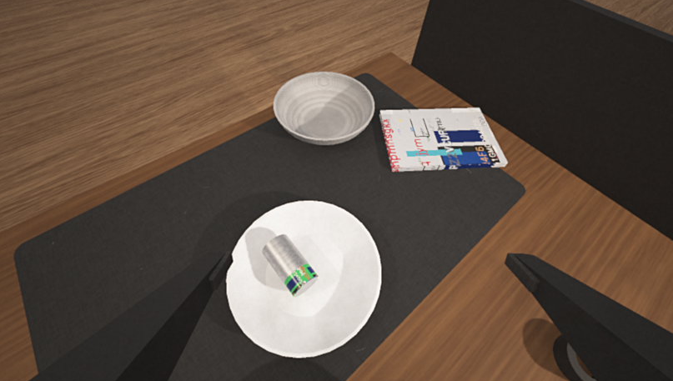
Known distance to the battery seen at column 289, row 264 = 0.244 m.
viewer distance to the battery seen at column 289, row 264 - 0.244 m
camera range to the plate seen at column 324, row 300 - 0.258 m
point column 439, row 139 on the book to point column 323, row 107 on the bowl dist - 0.179 m
